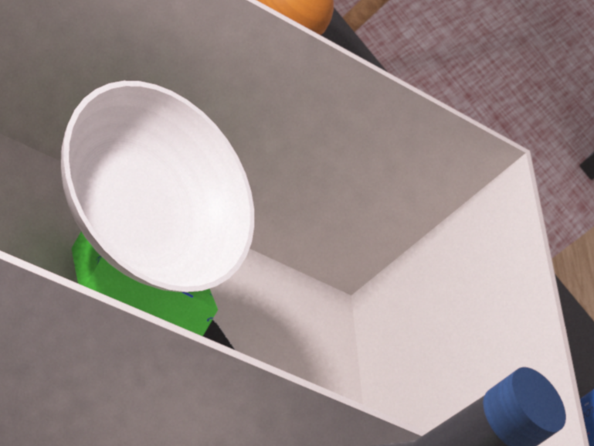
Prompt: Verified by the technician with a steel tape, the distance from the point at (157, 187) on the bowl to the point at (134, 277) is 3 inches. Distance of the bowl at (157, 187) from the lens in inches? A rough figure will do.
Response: 37

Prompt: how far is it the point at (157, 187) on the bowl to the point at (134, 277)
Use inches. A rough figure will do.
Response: 3

